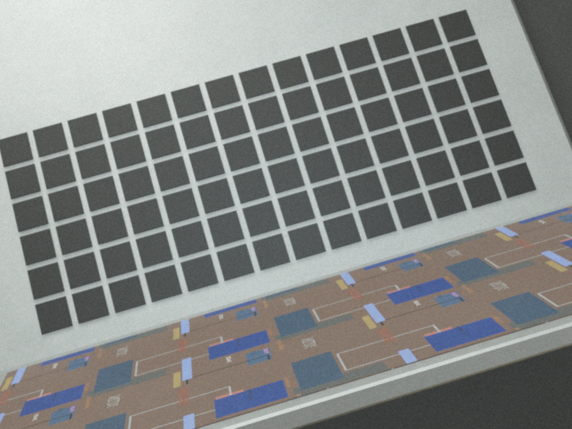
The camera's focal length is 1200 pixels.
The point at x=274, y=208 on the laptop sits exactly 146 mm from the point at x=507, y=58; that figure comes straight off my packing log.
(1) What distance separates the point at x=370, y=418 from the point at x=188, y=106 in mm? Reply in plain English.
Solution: Straight-line distance, the point at x=370, y=418 to the point at x=188, y=106: 184 mm.
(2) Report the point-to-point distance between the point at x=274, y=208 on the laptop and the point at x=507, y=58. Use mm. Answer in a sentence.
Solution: A string stretched from the point at x=274, y=208 on the laptop to the point at x=507, y=58 would measure 146 mm.
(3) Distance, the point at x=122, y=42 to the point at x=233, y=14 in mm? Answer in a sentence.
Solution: A string stretched from the point at x=122, y=42 to the point at x=233, y=14 would measure 60 mm.
